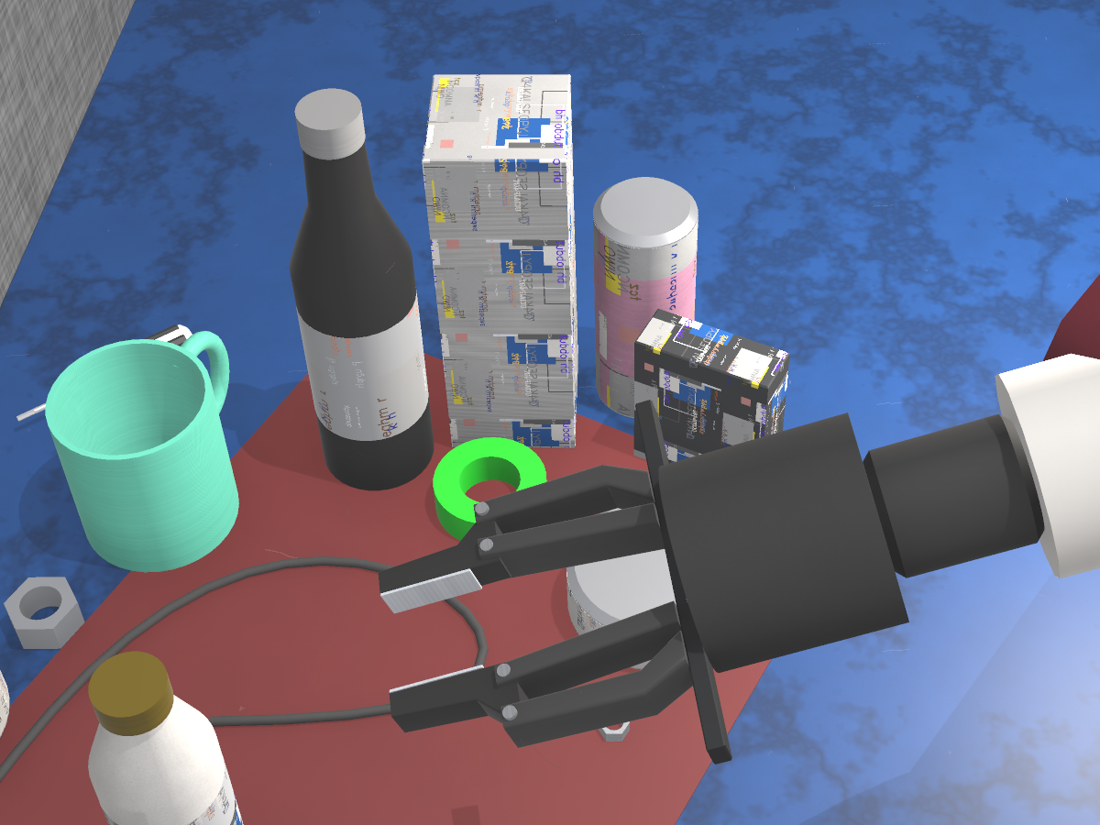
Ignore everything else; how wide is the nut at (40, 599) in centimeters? 3.2
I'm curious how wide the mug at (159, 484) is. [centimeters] 8
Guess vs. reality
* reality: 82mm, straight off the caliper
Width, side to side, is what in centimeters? 8.2
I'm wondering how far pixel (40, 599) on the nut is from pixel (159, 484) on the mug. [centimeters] 9.4
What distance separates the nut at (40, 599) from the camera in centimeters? 94.2
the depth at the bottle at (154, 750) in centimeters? 71.9
